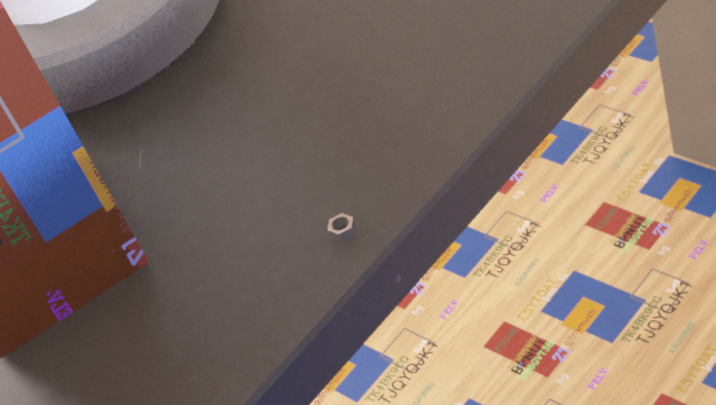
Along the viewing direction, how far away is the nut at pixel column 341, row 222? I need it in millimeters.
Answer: 534
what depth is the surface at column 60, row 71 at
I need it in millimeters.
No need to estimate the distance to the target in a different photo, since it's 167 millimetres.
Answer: 612
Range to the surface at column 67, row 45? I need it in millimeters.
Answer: 611
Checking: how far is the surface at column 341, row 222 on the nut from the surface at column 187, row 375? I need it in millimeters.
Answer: 85
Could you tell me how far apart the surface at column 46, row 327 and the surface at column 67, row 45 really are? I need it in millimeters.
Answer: 140
